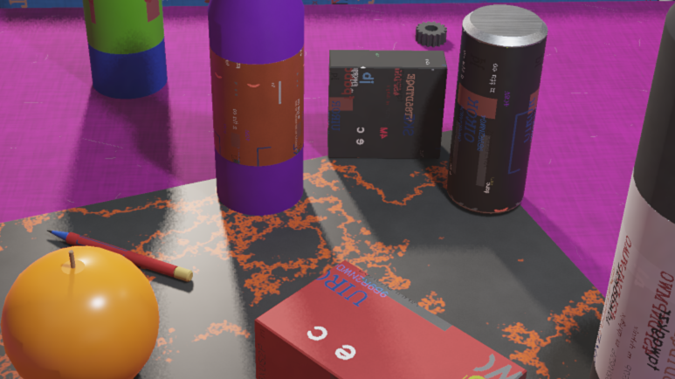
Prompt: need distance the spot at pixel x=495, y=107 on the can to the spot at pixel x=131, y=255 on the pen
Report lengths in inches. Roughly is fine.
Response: About 10 in.

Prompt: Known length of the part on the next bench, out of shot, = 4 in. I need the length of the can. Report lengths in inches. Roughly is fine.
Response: About 5 in.

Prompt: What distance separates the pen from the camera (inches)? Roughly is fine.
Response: About 26 in.

